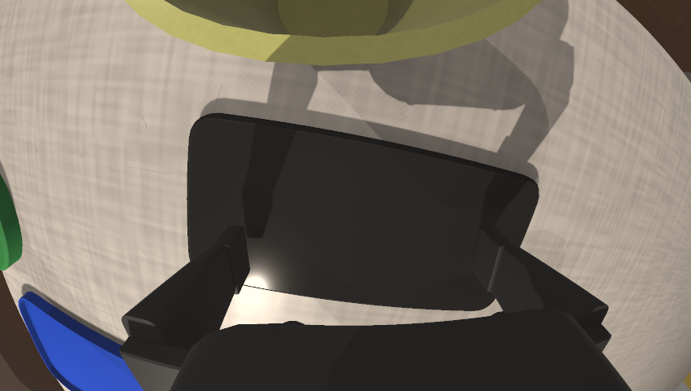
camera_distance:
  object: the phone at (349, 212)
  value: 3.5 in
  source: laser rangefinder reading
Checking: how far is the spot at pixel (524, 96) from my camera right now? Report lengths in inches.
approximately 3.3 in

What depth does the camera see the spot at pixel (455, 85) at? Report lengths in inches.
approximately 3.3 in

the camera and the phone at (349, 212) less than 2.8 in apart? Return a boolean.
false

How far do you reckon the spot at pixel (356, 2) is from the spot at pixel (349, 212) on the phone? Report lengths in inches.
approximately 2.4 in

